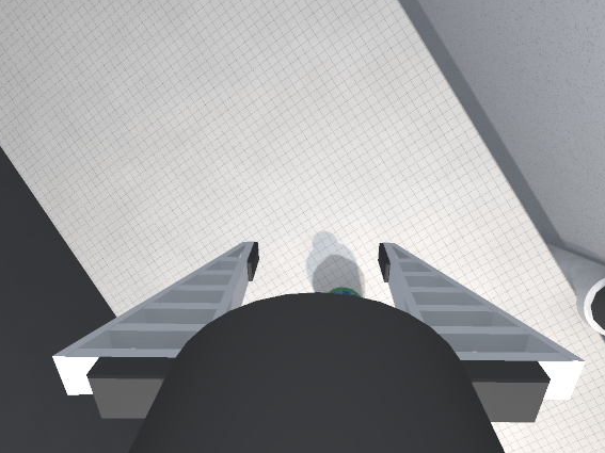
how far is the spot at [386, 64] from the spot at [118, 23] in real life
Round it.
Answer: 16 inches
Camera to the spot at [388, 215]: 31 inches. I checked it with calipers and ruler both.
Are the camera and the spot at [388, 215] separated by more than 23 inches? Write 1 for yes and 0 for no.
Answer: 1
